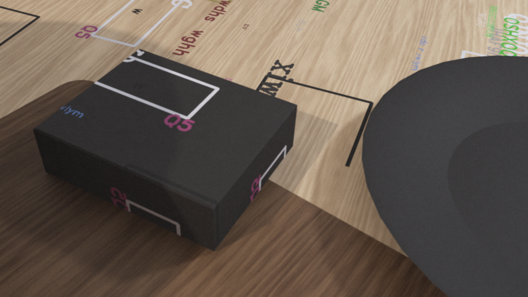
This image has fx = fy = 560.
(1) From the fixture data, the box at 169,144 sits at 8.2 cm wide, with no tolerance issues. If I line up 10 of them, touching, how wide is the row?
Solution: 82 cm.
